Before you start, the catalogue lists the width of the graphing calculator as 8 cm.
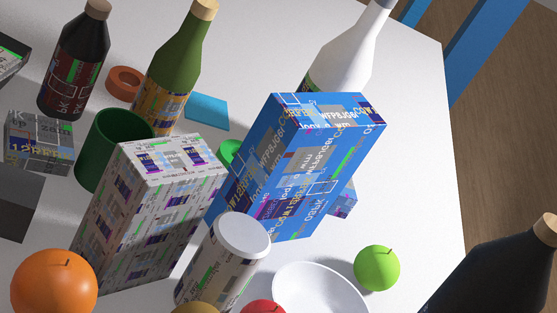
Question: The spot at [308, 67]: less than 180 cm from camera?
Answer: Yes

